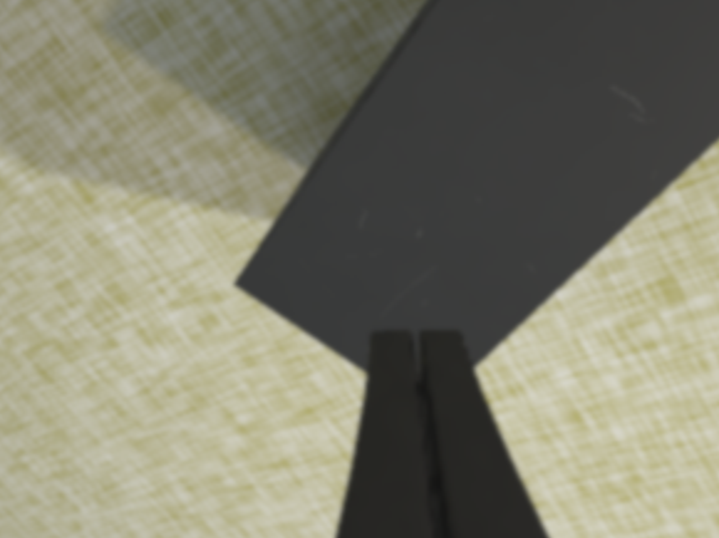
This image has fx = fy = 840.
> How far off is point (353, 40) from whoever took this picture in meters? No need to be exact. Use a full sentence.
The z-distance from the camera to point (353, 40) is 0.33 metres.
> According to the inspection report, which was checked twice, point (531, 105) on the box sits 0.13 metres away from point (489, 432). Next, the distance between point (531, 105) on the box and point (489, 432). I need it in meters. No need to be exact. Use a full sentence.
In the real scene, point (531, 105) on the box and point (489, 432) are separated by 0.13 metres, point to point.
